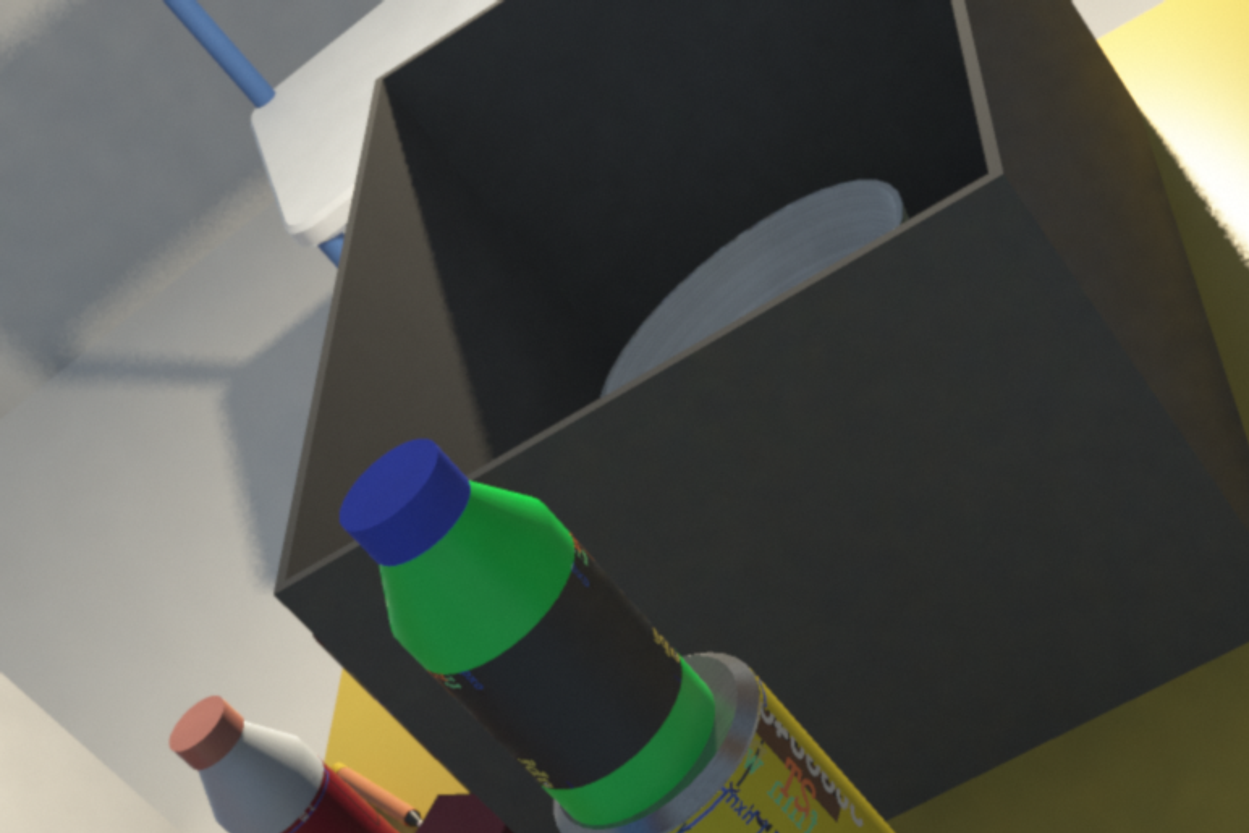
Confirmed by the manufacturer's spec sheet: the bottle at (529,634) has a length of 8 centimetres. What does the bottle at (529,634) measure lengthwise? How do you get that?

Physical size = 8.0 cm (as stated)
Answer: 8.0 cm
